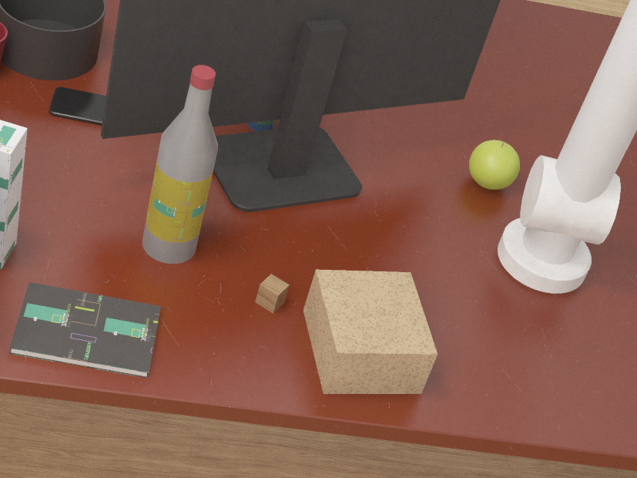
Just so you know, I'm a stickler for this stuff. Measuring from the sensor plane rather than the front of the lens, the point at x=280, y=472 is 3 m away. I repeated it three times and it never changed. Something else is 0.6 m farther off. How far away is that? 3.6 m
